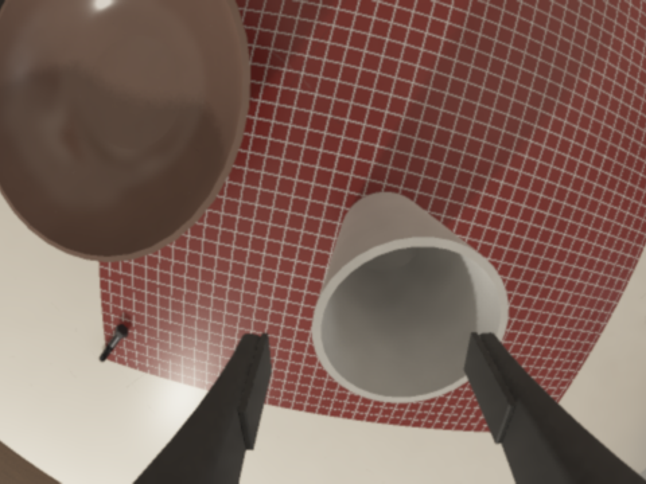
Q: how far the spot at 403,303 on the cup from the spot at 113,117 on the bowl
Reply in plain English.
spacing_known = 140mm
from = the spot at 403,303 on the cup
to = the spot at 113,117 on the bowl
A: Straight-line distance, the spot at 403,303 on the cup to the spot at 113,117 on the bowl: 140mm.
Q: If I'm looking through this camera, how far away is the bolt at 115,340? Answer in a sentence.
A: The distance between the lens and the bolt at 115,340 is 181mm.
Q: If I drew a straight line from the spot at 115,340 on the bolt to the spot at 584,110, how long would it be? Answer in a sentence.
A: The spot at 115,340 on the bolt and the spot at 584,110 are 253mm apart.
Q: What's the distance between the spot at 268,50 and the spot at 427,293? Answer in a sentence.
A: The straight-line distance between the spot at 268,50 and the spot at 427,293 is 109mm.
